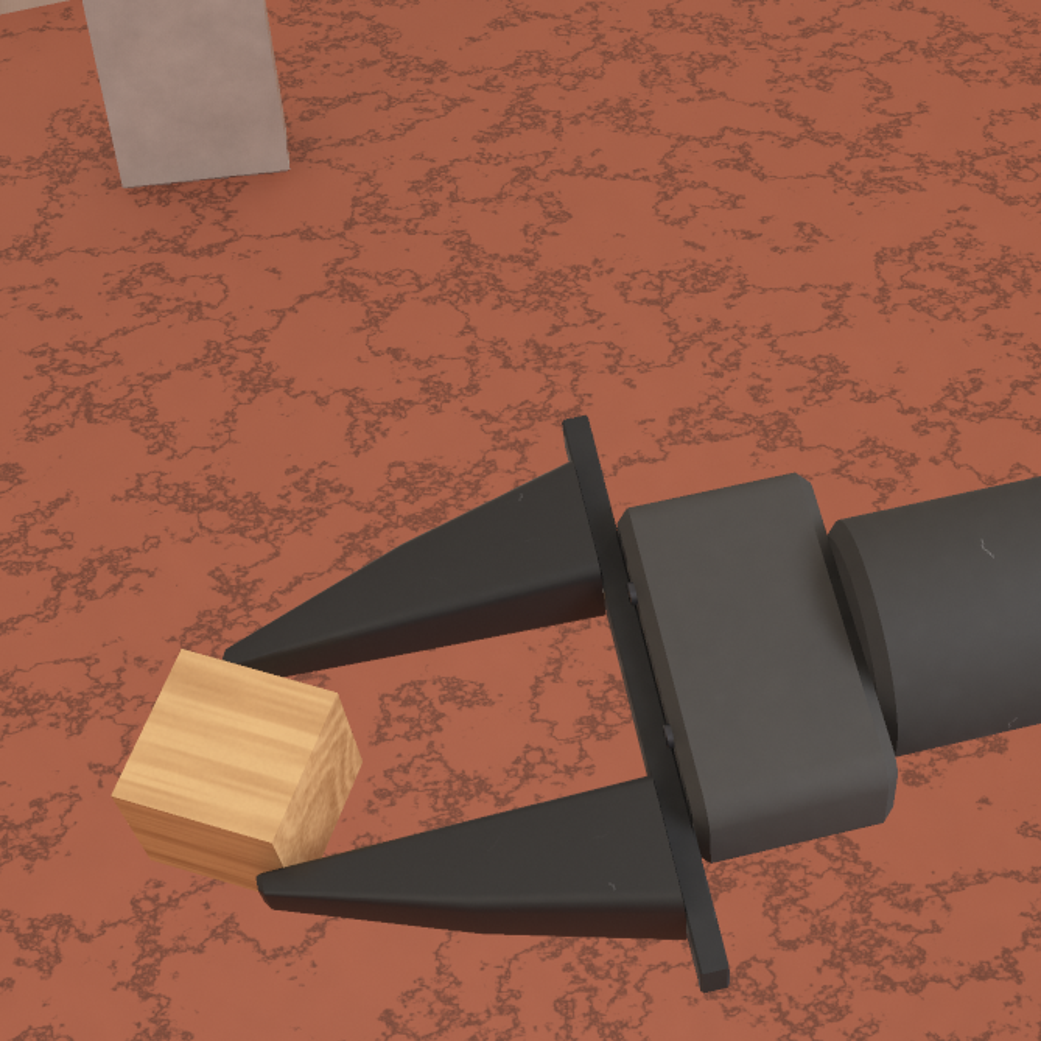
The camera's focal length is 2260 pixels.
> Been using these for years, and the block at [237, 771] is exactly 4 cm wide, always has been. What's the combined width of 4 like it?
16 cm
